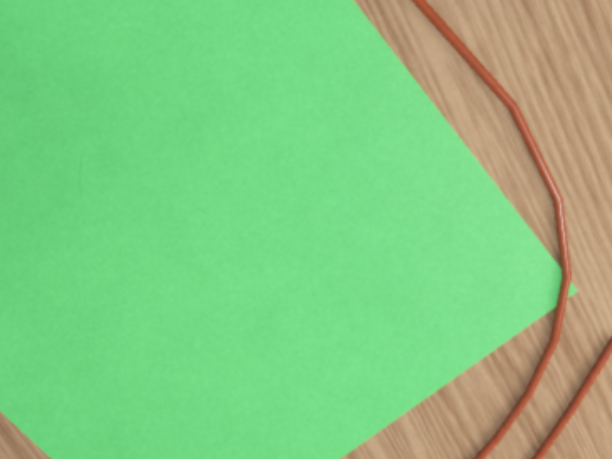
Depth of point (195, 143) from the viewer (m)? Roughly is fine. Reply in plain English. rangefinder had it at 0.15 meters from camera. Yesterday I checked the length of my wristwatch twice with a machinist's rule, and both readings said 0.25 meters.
0.15 meters.
